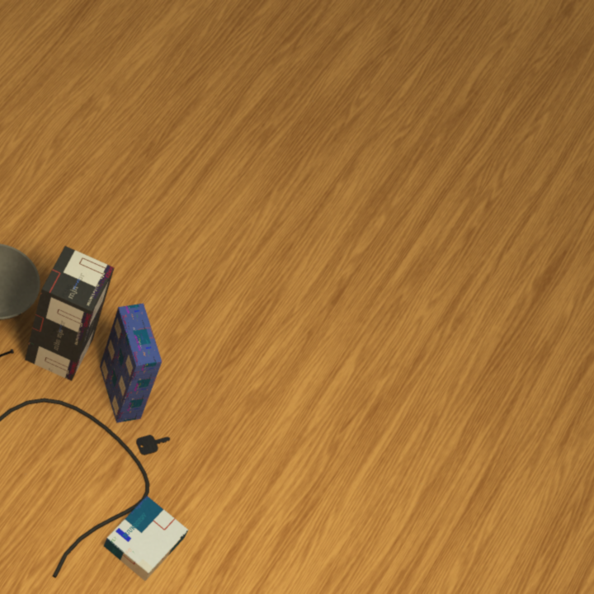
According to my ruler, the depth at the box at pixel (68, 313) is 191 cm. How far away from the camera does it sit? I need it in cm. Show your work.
Distance from the camera = 191.0 cm (from the question)
No estimate is needed, so the answer is 191.0 cm.
